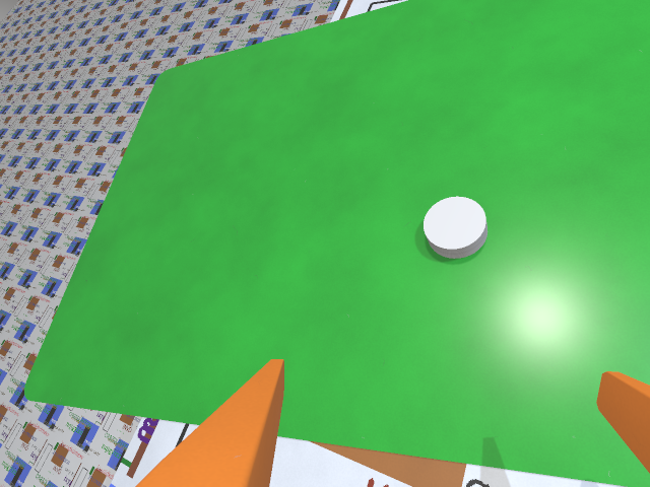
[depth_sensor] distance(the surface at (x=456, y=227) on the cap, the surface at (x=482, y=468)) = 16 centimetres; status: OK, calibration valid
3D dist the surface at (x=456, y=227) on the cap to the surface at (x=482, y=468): 16 centimetres
